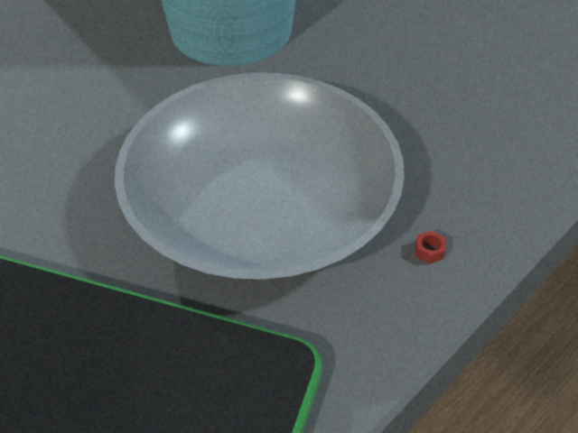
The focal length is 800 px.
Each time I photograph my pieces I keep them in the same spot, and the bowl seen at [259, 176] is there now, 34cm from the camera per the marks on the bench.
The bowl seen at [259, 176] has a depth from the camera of 34cm.
